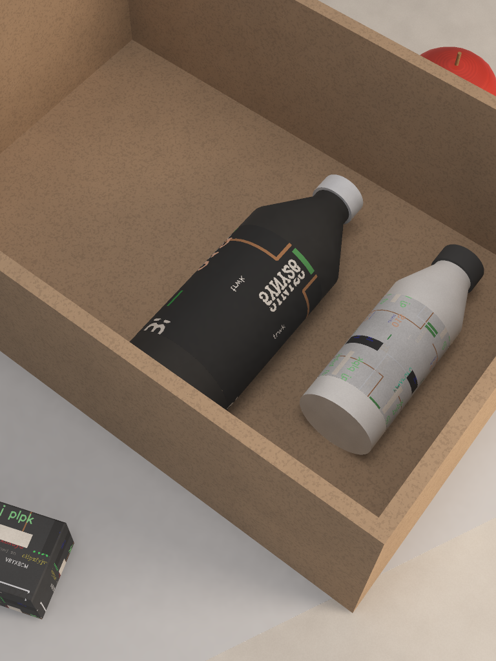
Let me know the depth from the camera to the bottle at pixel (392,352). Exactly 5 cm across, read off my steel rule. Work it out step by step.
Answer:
Actual size ≈ 5.0 cm (from the question)
Opposite edges: (365, 318), (431, 371)
Apparent size = √((431 - 365)² + (371 - 318)²) = 85 px
Focal length ≈ 1000 px
Distance = focal length × actual size / apparent size = 1000 × 5.0 / 85 = 58.8 cm
